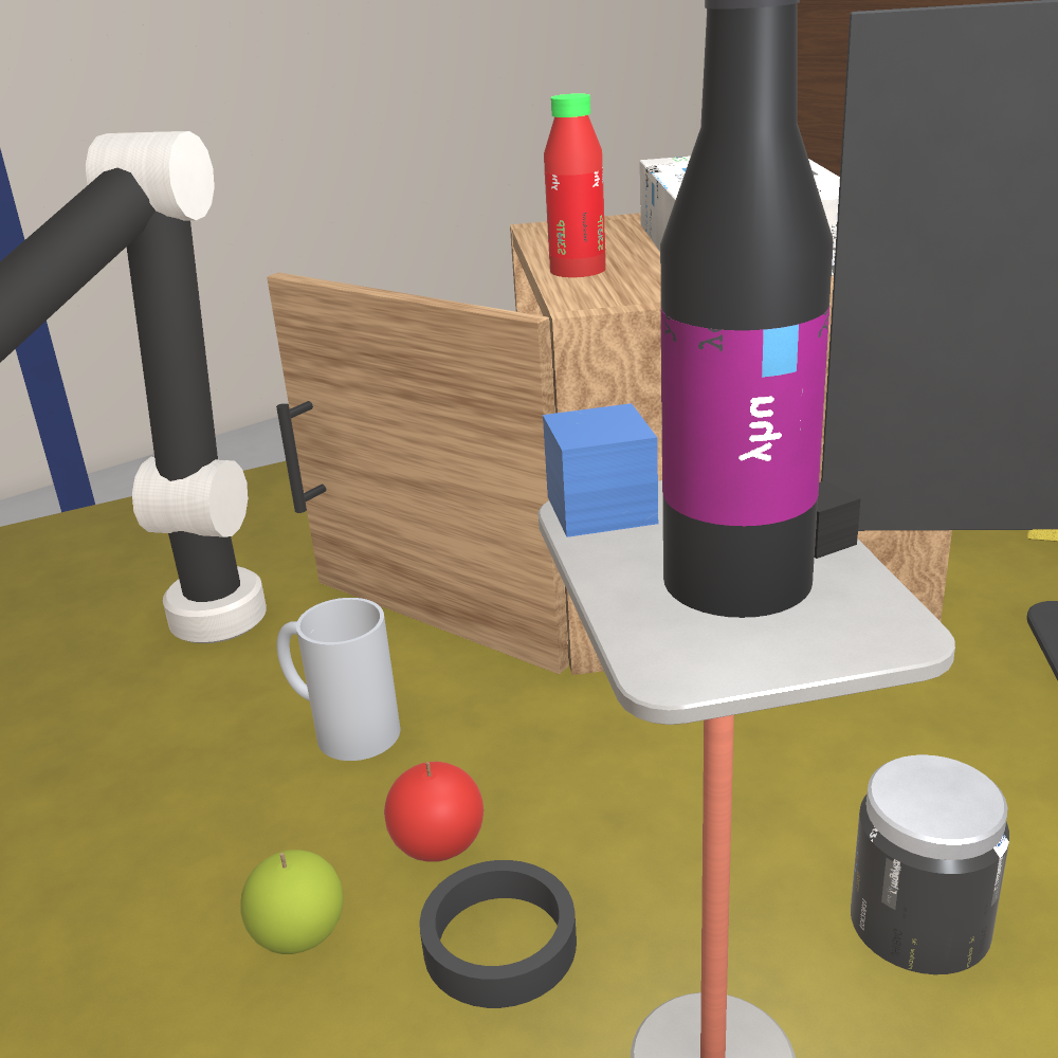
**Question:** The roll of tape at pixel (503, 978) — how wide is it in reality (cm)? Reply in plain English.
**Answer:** I'd say 9.4 centimeters.

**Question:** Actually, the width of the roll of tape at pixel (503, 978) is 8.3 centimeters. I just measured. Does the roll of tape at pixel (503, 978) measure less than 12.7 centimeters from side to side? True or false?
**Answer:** true

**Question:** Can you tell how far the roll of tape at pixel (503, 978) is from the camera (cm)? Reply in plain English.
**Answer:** 57.9 centimeters from the camera.

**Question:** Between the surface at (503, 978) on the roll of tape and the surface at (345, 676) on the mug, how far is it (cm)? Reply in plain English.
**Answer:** Straight line: 23.6 centimeters.

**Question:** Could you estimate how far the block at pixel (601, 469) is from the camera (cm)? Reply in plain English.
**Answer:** 43.8 centimeters.

